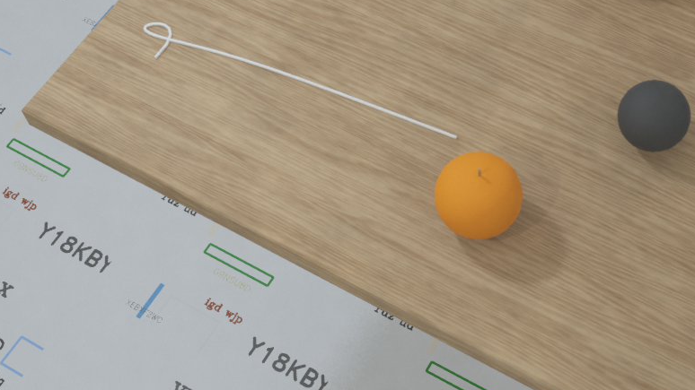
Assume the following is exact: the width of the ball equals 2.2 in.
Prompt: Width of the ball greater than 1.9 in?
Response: yes

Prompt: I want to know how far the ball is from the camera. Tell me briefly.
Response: 35.6 in.

